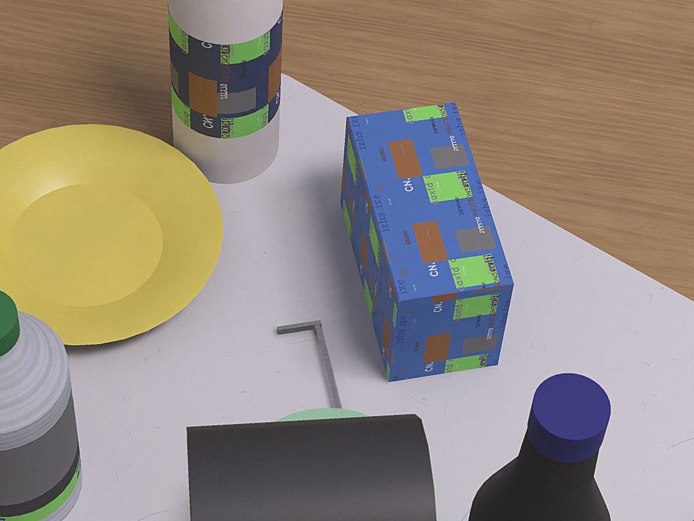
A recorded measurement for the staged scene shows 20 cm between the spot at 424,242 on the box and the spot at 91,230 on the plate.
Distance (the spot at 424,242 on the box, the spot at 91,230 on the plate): 20 cm
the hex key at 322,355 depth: 103.3 cm
